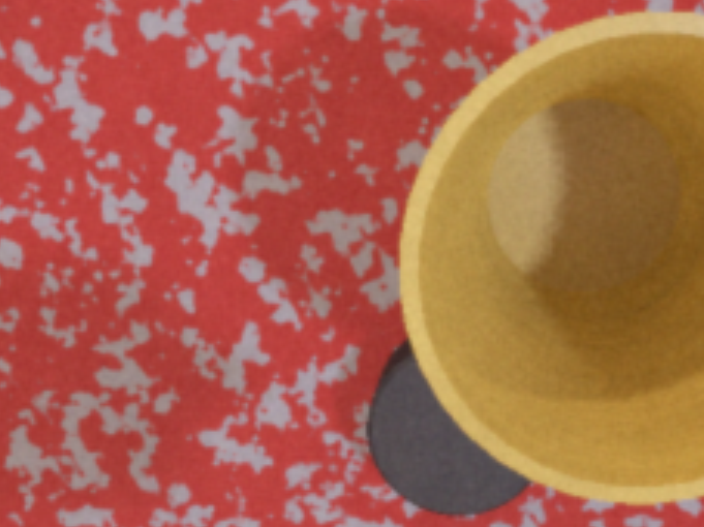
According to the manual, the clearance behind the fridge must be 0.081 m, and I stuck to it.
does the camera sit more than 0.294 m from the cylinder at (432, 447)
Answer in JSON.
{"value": false}
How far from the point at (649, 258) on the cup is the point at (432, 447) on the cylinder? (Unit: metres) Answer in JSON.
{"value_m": 0.075}
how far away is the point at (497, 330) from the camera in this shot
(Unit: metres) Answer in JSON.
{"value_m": 0.2}
